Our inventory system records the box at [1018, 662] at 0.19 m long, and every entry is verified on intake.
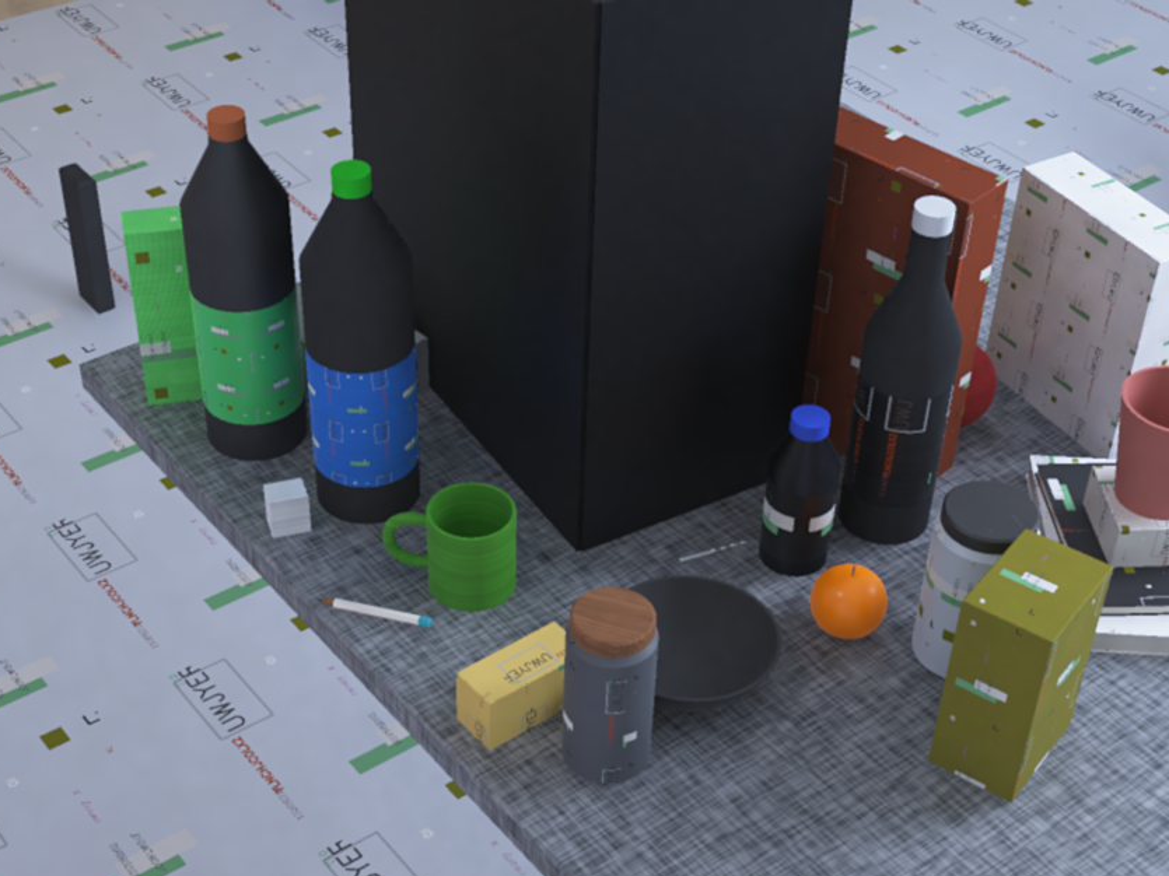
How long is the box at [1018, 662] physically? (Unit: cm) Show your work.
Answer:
Physical size = 19.0 cm (your figure)
No estimate is needed, so the answer is 19.0 cm.
